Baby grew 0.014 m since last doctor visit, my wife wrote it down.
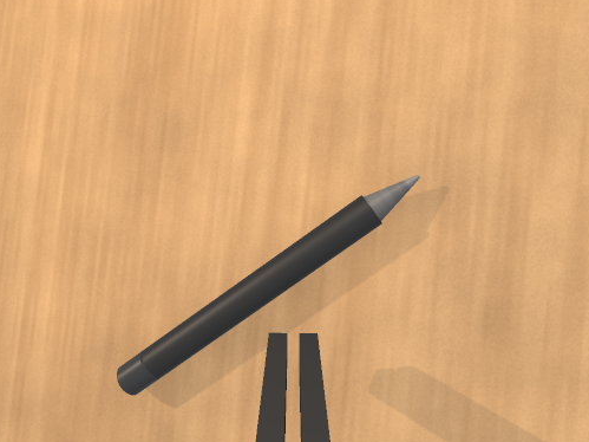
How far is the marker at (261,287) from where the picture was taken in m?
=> It's about 0.169 m away.
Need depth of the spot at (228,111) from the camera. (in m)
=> It's roughly 0.186 m from the lens.
